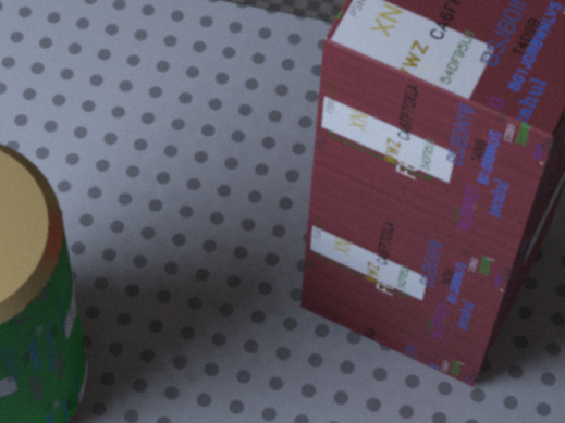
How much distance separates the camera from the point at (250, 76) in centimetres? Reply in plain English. 73.3 centimetres or so.
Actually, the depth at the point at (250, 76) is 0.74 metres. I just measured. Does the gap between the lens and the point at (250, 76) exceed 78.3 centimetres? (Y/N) N
